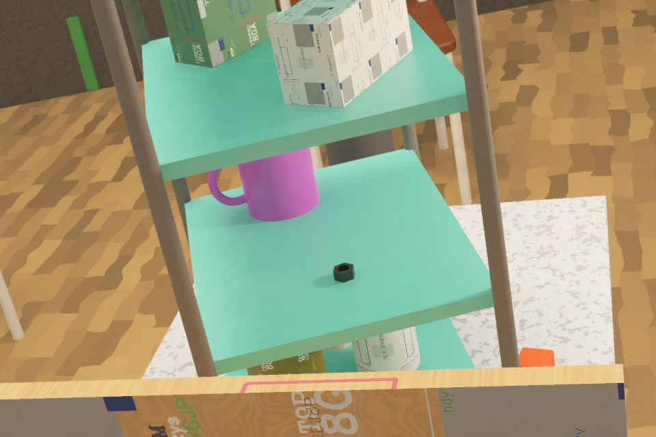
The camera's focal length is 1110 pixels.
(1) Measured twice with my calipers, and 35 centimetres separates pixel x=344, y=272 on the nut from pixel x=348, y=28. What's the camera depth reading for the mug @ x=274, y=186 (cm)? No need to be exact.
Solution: 165 centimetres
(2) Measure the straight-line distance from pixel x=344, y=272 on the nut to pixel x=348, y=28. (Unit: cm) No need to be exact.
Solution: 35 centimetres
